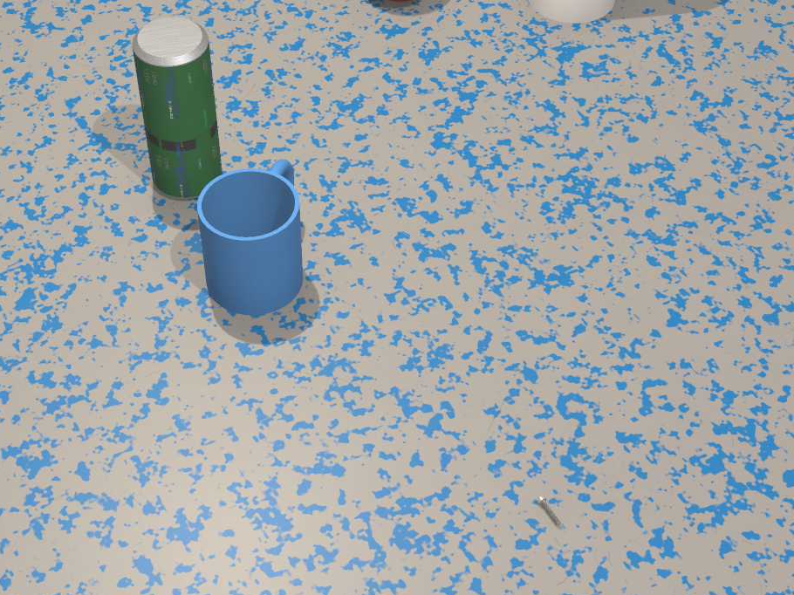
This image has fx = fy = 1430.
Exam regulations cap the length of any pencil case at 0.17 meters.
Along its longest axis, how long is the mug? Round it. 0.1 meters.
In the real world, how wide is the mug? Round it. 0.07 meters.
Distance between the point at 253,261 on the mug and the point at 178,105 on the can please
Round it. 0.13 meters.
